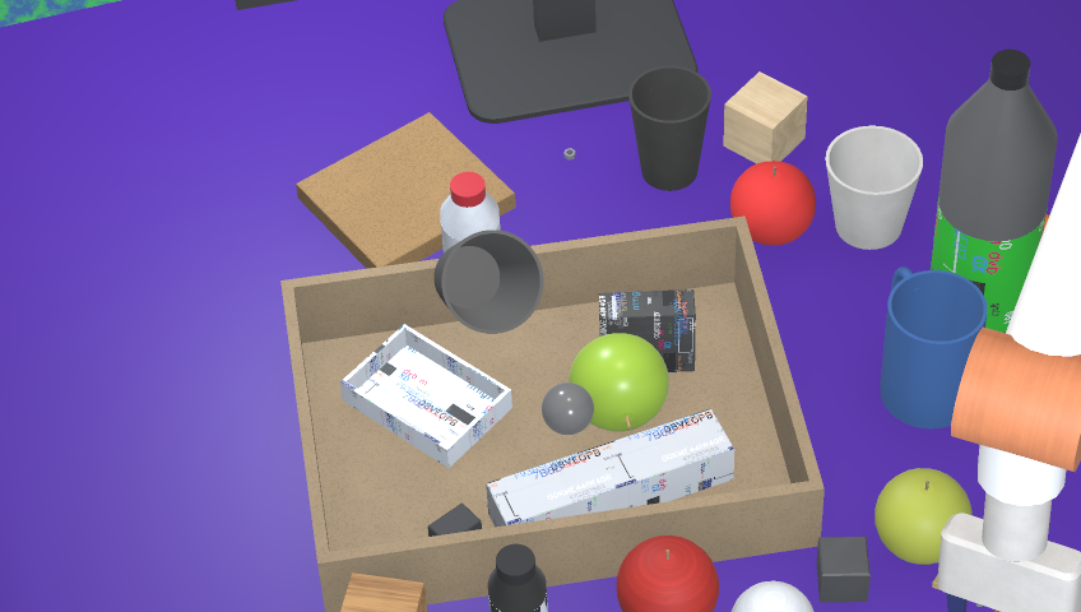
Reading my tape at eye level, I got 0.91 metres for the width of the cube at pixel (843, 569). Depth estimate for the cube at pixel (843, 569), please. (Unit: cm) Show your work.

0.91 metres can't be right, so I'll go by the picture.
Real size ≈ 4.0 cm
Edge pixels: (817, 569), (868, 569)
Size in the image = 868 - 817 = 51 px
Focal length ≈ 2730 px
Depth = focal length · real size / size in the image = 2730 · 4.0 / 51 = 214.1 cm
